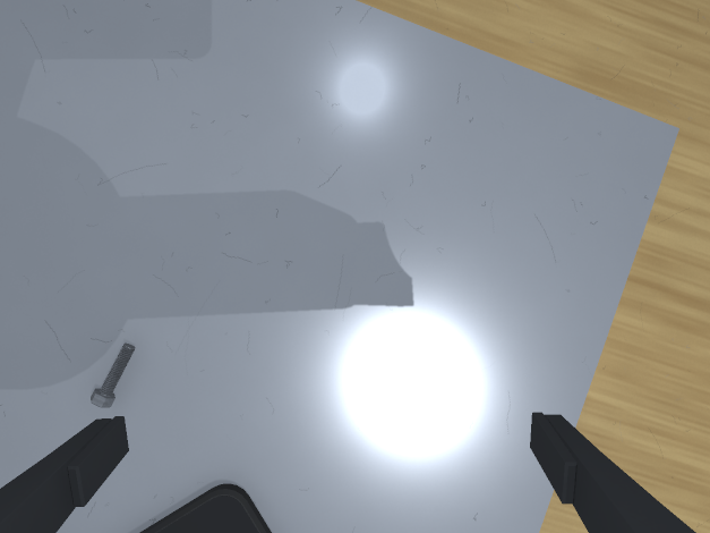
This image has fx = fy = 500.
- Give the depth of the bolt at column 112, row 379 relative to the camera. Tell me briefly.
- The depth is 198 mm.
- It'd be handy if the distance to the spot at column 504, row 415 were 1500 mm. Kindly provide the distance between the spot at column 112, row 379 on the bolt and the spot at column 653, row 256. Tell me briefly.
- The distance is about 236 mm.
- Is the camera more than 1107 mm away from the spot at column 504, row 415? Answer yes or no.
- no
